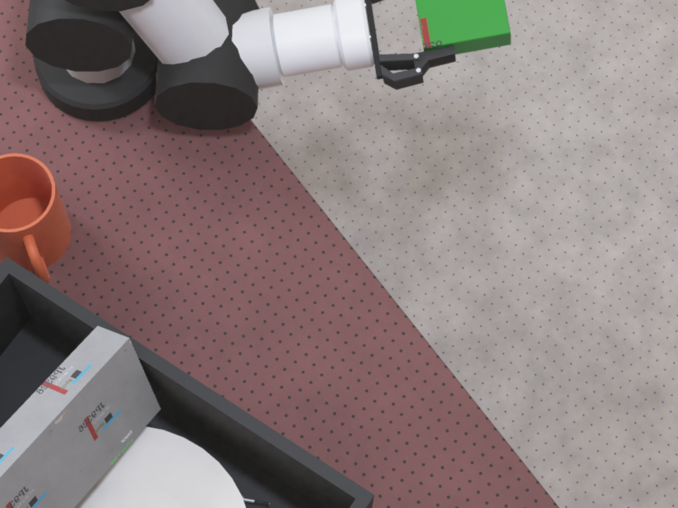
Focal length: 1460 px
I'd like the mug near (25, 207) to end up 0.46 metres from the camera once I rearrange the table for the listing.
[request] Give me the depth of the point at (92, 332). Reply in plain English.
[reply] Along the camera's viewing axis, the point at (92, 332) is 1.29 metres out.
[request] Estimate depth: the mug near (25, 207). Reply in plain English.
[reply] The distance from the camera to the mug near (25, 207) is 1.48 metres.
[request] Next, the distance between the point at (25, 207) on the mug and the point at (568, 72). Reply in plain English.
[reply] The straight-line distance between the point at (25, 207) on the mug and the point at (568, 72) is 1.15 metres.
